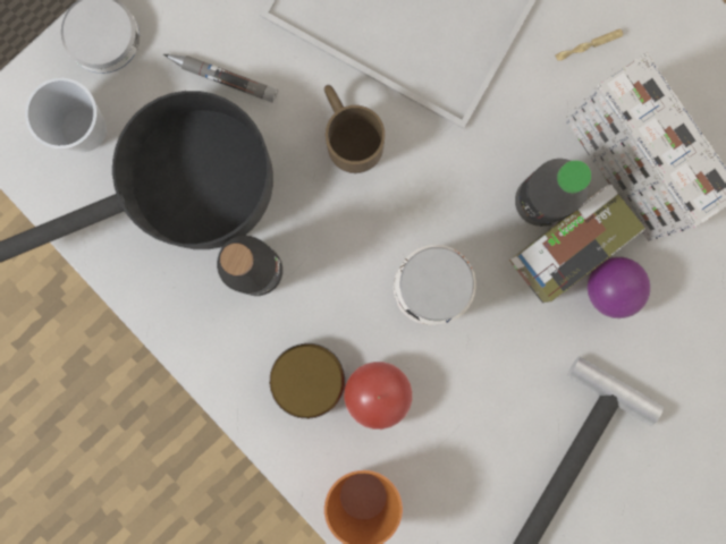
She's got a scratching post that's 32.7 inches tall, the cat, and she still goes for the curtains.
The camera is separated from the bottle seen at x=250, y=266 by 46 inches.
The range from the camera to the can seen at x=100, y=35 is 54 inches.
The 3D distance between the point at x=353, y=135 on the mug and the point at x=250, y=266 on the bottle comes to 11.5 inches.
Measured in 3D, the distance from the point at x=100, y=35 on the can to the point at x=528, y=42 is 19.3 inches.
